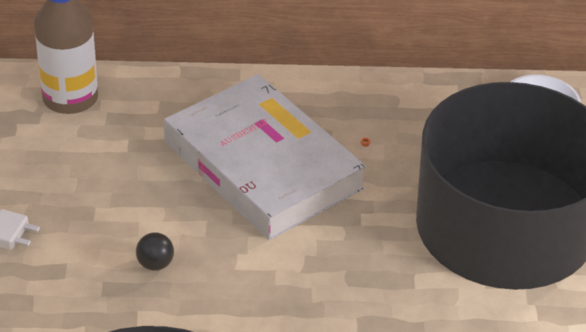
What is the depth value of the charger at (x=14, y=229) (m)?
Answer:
approximately 1.7 m
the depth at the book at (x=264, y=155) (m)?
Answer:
approximately 1.7 m
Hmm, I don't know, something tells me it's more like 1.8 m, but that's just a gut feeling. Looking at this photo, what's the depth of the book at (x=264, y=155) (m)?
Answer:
approximately 1.7 m
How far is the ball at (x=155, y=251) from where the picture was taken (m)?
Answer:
approximately 1.6 m
